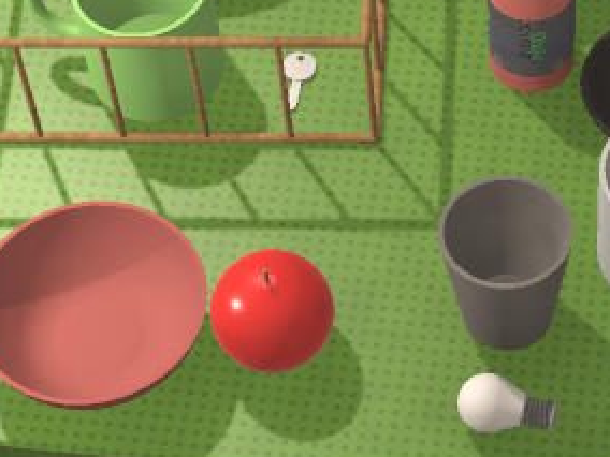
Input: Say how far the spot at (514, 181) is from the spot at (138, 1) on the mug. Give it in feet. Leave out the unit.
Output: 0.9
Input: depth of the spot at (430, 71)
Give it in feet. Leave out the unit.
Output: 5
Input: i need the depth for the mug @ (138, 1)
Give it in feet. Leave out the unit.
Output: 5.1
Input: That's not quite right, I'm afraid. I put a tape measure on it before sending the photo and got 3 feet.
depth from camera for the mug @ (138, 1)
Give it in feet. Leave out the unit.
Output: 3
